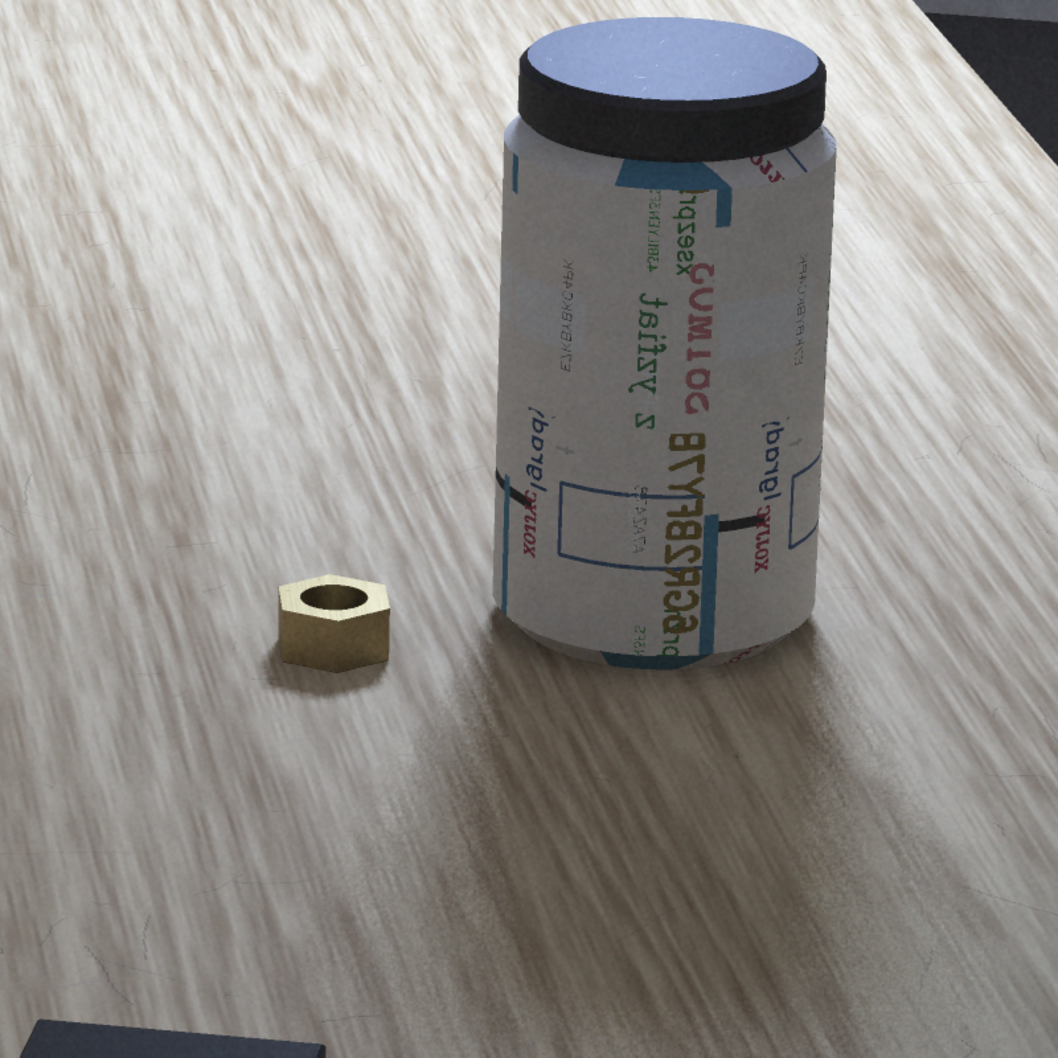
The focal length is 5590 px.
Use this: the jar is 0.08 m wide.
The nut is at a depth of 1.38 m.
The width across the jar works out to 0.08 m.
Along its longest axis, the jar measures 0.16 m.
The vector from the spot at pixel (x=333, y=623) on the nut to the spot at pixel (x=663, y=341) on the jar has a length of 0.11 m.
